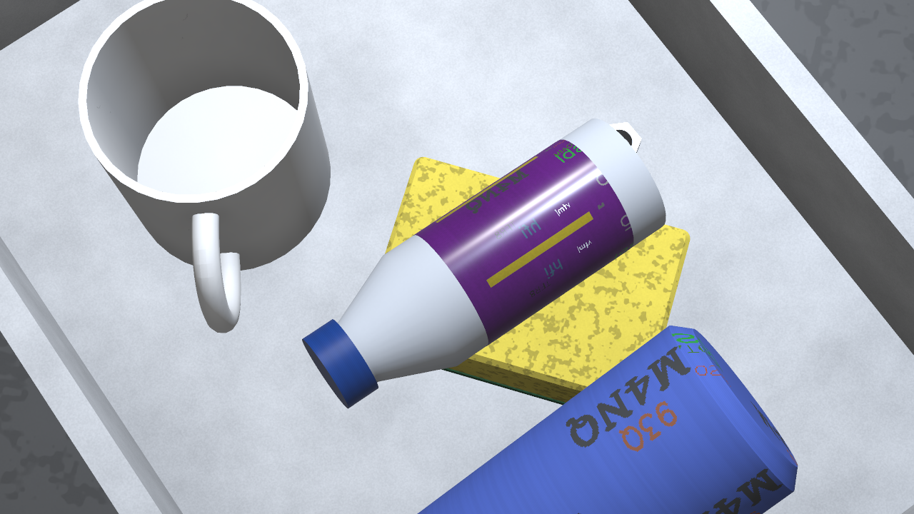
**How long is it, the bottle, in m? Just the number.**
0.137

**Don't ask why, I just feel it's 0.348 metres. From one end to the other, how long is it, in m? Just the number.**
0.137

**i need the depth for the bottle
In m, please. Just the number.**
0.564

